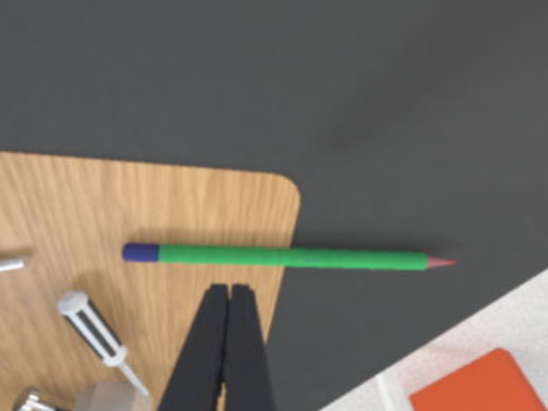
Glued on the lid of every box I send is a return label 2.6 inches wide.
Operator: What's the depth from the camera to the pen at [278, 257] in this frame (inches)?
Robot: 5.4 inches
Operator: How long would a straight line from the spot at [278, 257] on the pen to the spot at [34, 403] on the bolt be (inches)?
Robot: 6.6 inches
